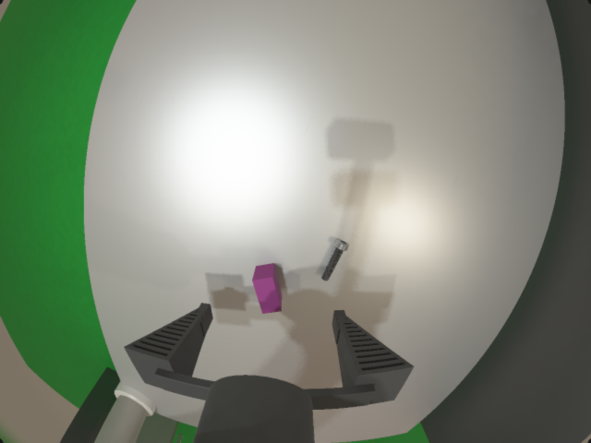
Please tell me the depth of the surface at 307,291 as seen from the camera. About 21.7 cm.
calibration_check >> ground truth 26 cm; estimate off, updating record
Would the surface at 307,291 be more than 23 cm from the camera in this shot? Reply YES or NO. YES.
